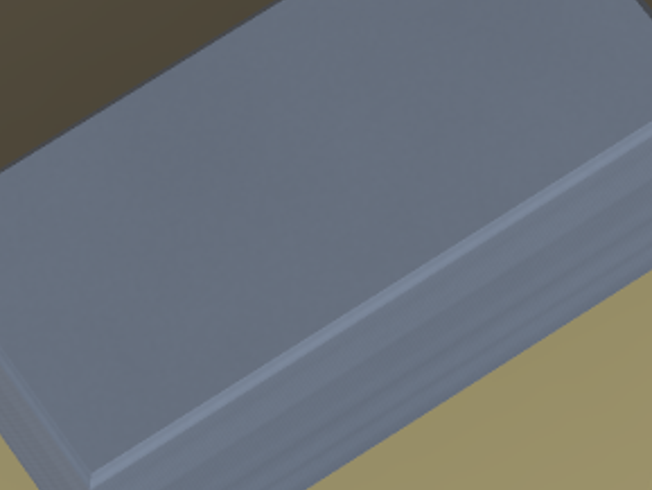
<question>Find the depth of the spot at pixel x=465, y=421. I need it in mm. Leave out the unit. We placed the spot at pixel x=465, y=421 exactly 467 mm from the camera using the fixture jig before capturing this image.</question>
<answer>467</answer>
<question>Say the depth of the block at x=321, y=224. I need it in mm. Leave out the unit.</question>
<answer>446</answer>
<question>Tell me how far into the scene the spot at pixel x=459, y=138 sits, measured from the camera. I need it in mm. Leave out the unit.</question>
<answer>449</answer>
